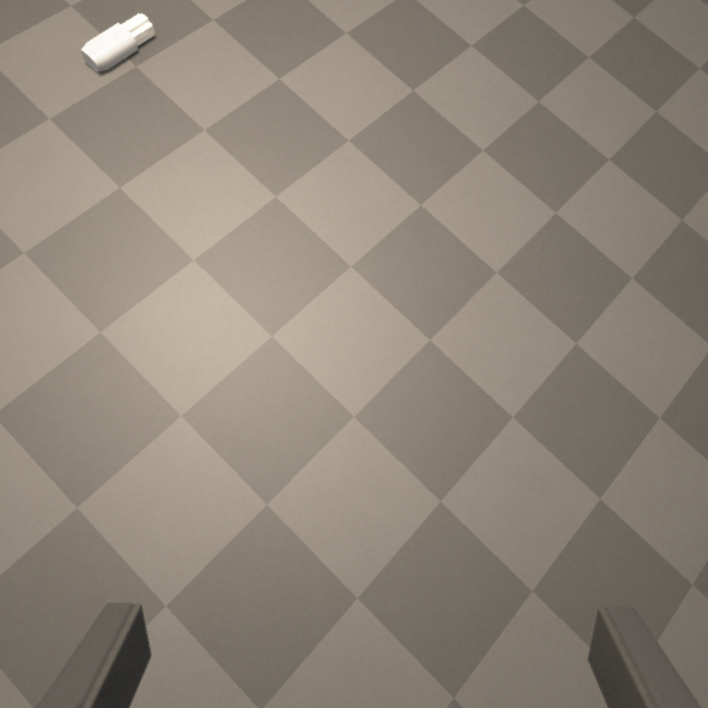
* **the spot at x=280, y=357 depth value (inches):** 11.1
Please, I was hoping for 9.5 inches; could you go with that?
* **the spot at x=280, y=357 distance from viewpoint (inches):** 11.1
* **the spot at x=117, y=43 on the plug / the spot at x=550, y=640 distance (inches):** 15.5
